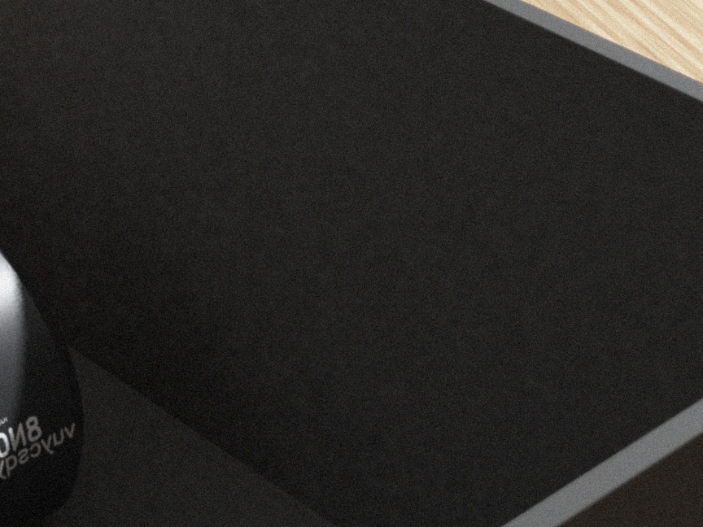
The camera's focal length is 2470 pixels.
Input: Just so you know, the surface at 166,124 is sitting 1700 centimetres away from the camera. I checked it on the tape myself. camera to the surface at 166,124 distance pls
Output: Roughly 61.2 centimetres. The 1700 centimetres figure must have the wrong number or unit.
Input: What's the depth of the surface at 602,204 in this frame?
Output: 50.2 centimetres
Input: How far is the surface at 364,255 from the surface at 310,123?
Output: 3.3 centimetres
